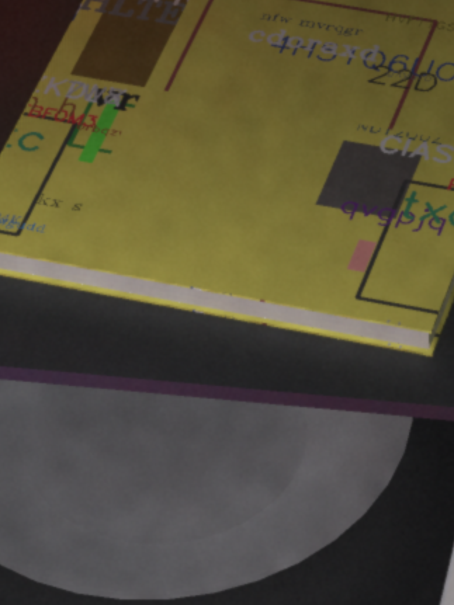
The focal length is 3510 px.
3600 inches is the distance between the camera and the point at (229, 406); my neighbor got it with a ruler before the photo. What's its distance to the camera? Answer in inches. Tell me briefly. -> It looks closer to 58.4 inches, so I'd double-check that 3600 inches.
